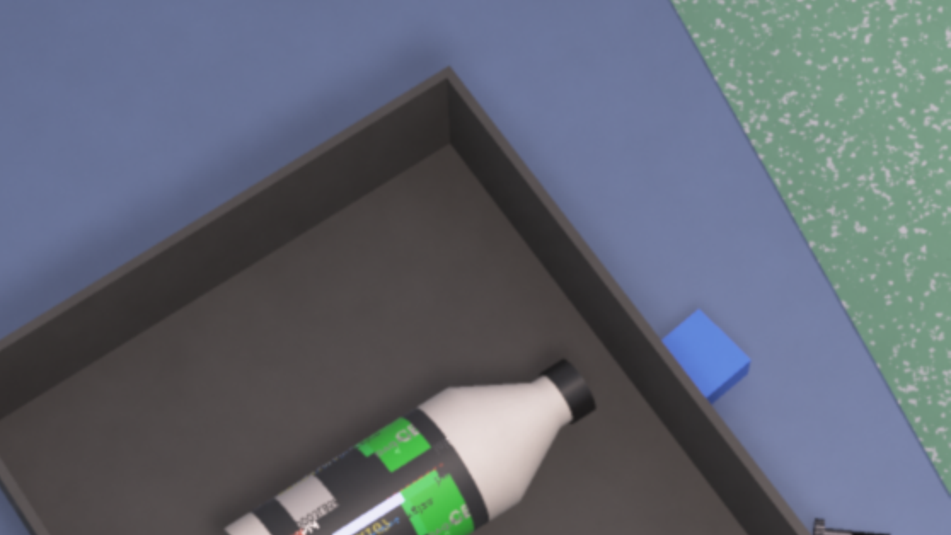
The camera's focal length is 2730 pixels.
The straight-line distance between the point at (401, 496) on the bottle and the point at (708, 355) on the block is 0.18 meters.
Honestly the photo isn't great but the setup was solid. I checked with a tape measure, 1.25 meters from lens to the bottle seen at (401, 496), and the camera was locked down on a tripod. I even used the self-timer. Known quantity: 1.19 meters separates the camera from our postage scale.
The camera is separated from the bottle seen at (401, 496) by 1.25 meters.
